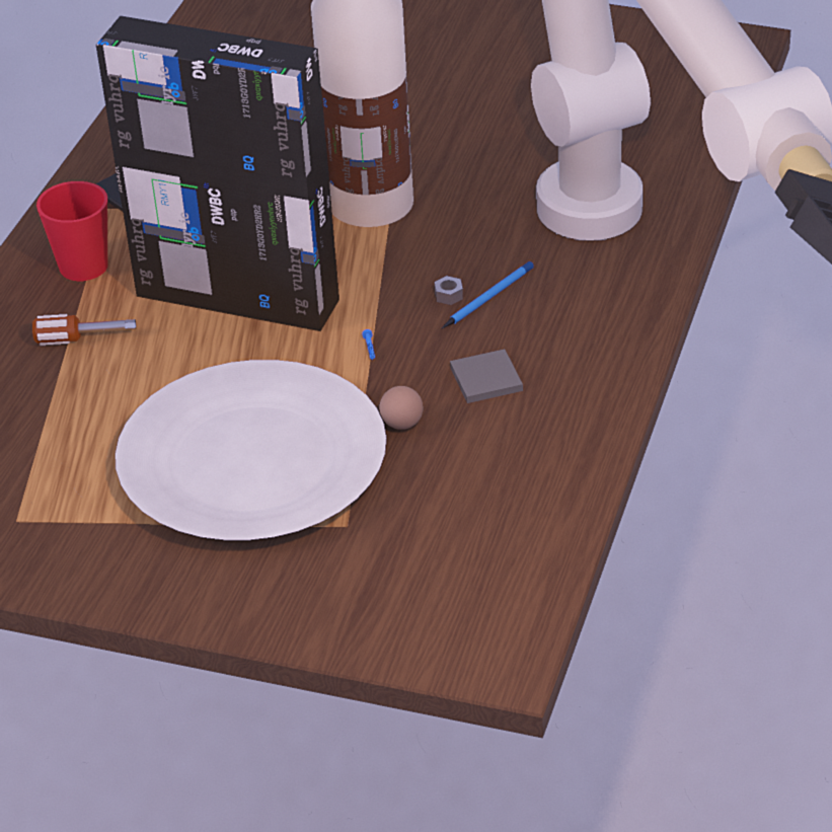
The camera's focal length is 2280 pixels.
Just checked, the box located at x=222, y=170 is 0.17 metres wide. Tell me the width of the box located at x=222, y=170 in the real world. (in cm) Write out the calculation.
Real span ≈ 17.0 cm (as stated)
No estimate is needed, so the answer is 17.0 cm.
